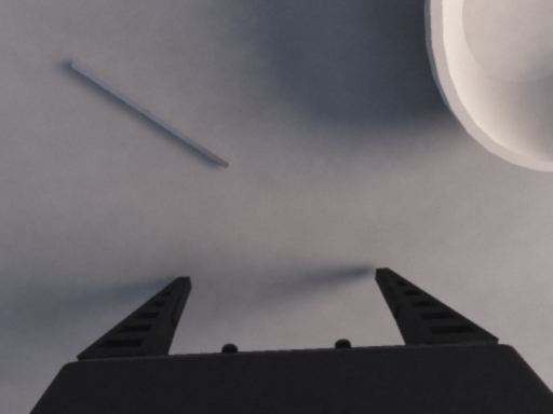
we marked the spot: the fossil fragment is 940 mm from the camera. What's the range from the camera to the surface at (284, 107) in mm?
116 mm.

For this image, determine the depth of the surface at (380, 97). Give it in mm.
116 mm.

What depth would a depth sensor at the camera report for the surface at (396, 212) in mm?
136 mm.

